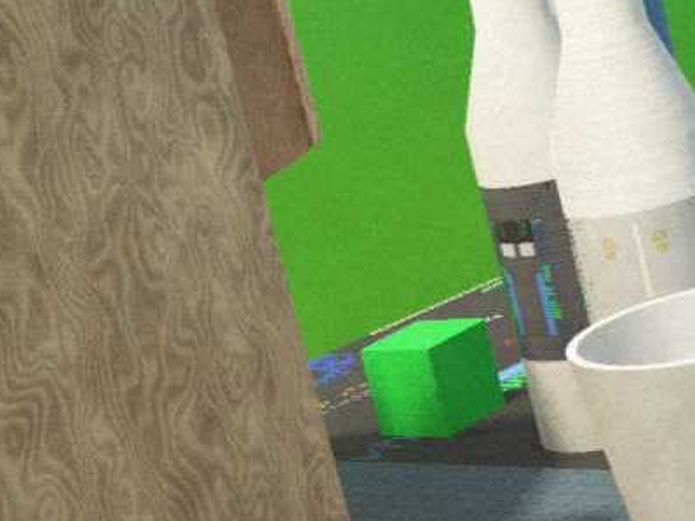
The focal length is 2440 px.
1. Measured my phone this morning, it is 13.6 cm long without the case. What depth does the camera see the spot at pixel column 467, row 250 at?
Around 428.4 cm.
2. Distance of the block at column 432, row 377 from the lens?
Around 107.9 cm.
